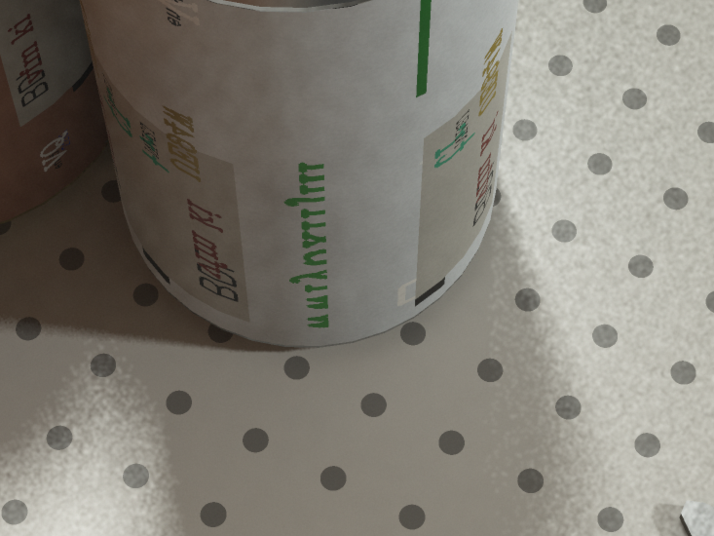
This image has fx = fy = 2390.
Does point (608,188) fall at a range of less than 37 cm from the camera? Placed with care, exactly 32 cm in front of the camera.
yes
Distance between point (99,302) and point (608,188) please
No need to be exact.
approx. 7 cm
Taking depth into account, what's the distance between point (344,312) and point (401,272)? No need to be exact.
approx. 1 cm
